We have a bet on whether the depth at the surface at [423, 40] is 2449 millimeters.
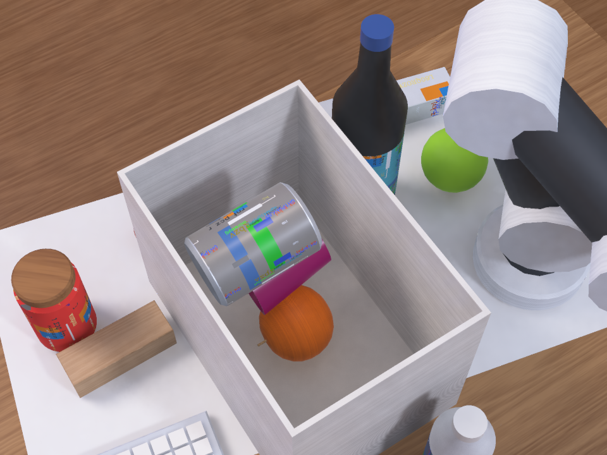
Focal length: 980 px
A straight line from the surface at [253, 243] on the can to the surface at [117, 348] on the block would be 229 millimeters long.
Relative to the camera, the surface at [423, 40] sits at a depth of 2115 millimeters.
